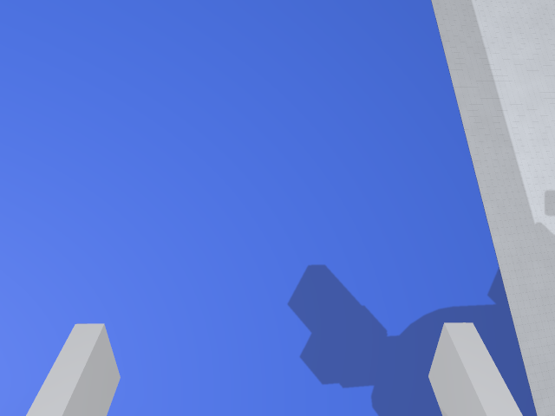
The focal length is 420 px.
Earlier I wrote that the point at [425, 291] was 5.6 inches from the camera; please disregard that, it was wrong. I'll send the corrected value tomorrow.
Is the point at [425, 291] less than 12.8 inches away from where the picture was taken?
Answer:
Yes.
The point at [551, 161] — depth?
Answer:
48 inches.
